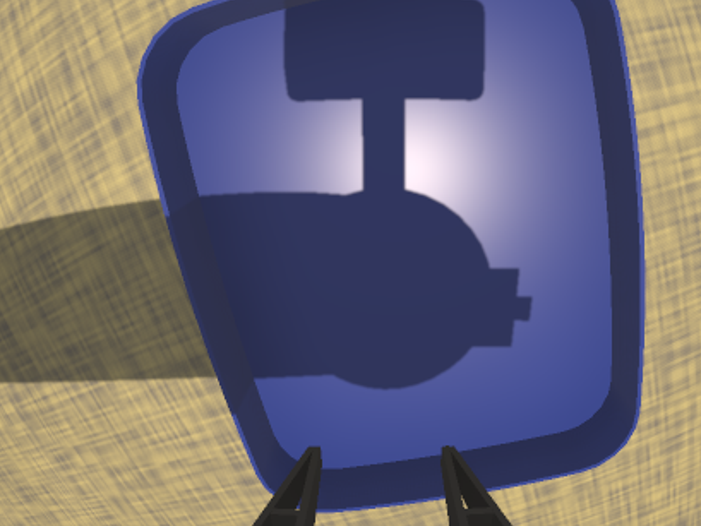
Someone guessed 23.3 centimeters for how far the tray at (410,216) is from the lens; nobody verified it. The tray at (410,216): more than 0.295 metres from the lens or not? no
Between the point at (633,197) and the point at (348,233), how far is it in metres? around 0.117 metres
